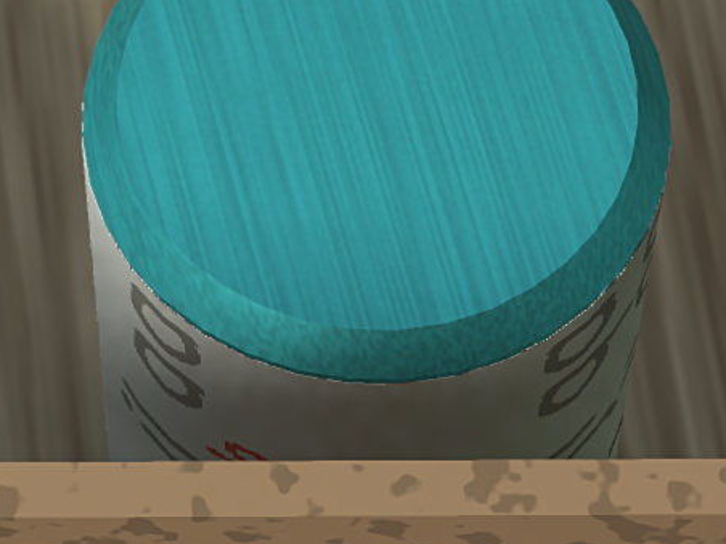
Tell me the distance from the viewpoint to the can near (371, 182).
~436 mm.
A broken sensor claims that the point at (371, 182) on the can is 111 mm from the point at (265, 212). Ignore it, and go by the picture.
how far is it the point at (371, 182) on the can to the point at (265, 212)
~12 mm.
